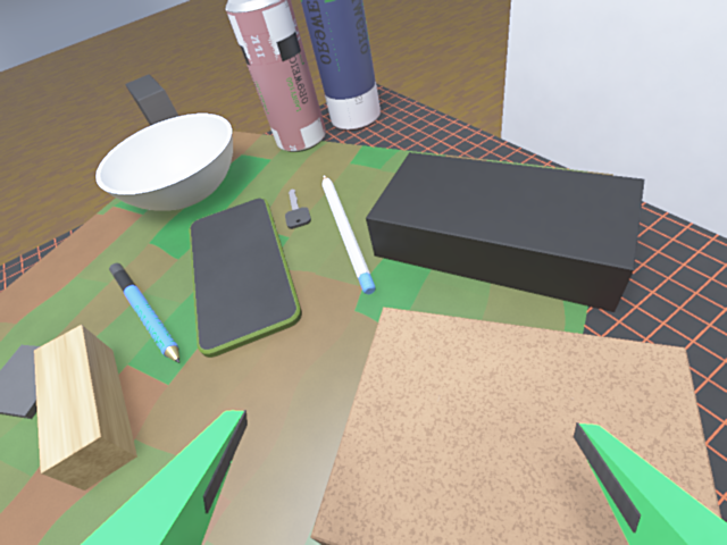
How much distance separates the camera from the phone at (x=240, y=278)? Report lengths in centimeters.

30.2 centimetres.

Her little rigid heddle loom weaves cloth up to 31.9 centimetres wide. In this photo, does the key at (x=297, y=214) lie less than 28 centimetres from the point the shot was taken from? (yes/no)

No.

